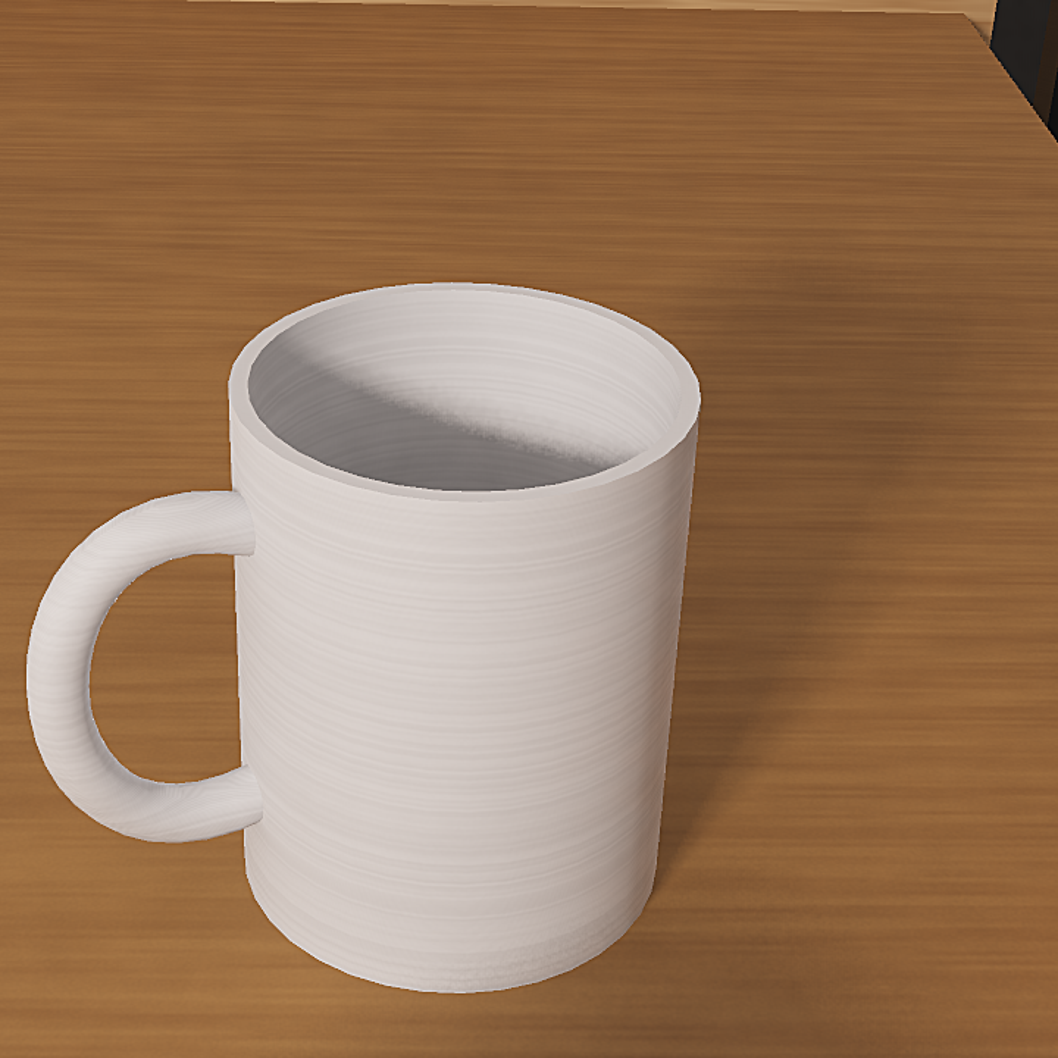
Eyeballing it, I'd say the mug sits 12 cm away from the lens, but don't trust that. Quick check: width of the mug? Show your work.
Distance ≈ 34.0 cm
Edge pixels: (43, 598), (674, 658)
Apparent span = √((674 − 43)² + (658 − 598)²) = 634 px
Focal length ≈ 2130 px
Actual span = distance × apparent span / focal length = 34.0 × 634 / 2130 = 10.1 cm
